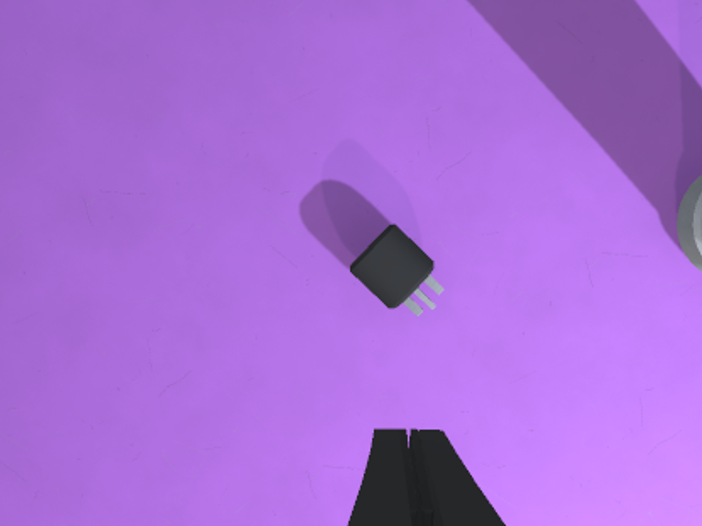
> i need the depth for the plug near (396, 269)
28.7 cm.
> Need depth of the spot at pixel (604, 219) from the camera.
31.1 cm.
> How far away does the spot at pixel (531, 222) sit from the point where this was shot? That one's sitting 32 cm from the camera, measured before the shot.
32 cm.
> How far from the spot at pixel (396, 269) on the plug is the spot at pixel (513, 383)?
13.7 cm.
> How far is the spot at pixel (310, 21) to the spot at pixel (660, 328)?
35.5 cm.
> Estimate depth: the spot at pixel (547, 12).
30.6 cm.
